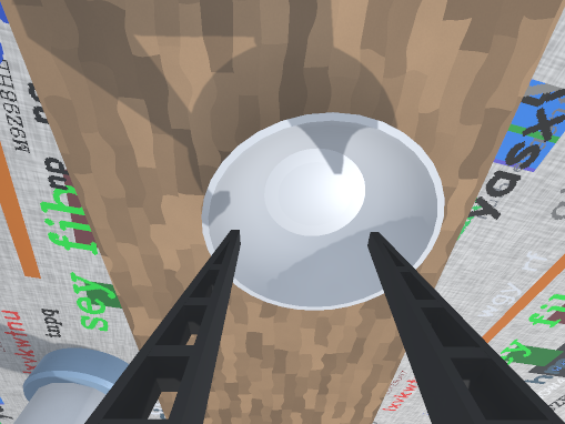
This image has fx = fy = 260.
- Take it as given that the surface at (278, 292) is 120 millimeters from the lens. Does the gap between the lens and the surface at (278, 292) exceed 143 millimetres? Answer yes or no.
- no
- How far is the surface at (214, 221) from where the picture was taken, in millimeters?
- It's 99 millimetres away.
